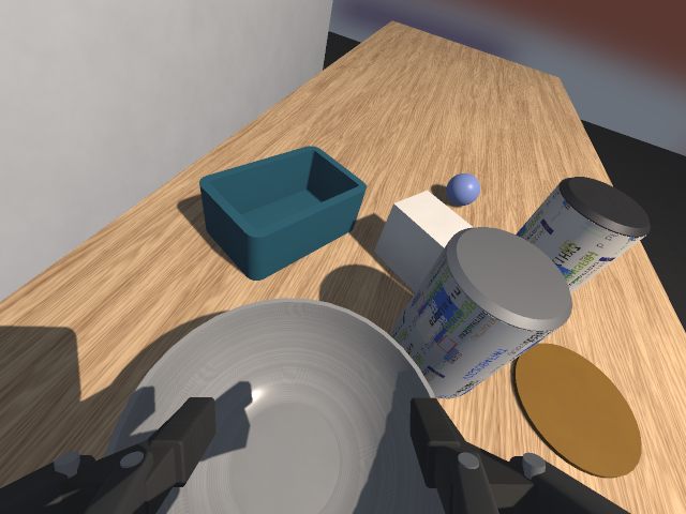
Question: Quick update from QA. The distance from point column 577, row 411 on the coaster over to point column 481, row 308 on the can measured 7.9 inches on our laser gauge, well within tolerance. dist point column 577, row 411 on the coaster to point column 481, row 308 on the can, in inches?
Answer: Straight line: 7.9 inches.

